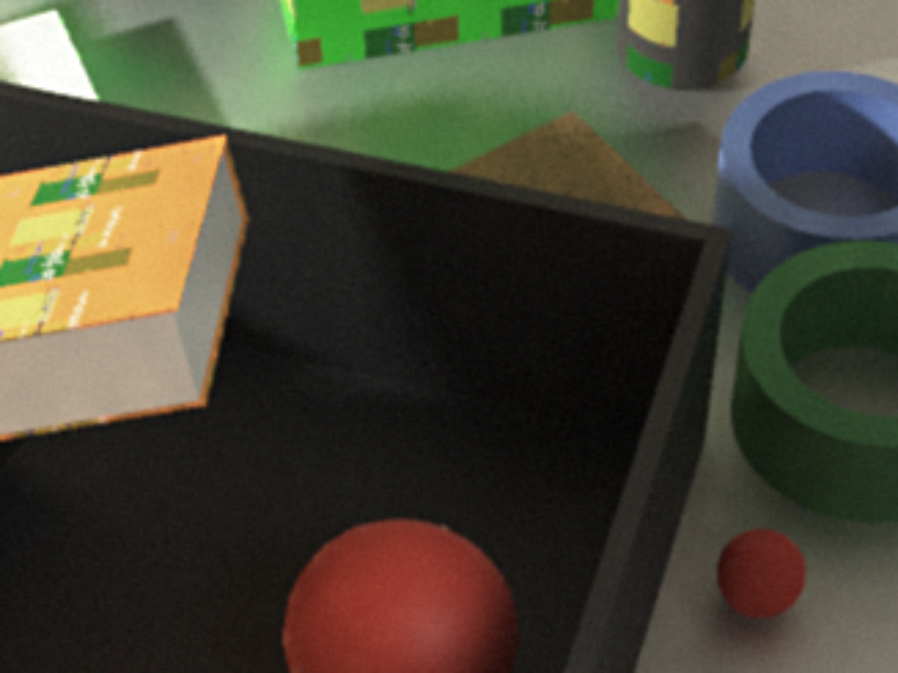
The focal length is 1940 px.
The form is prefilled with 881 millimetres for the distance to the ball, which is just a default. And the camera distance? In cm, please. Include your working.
Real size ≈ 3.2 cm
Endpoints: (718, 572), (806, 572)
Size in the image = 806 - 718 = 88 px
Depth = focal length × real size / size in the image = 1940 × 3.2 / 88 = 70.5 cm
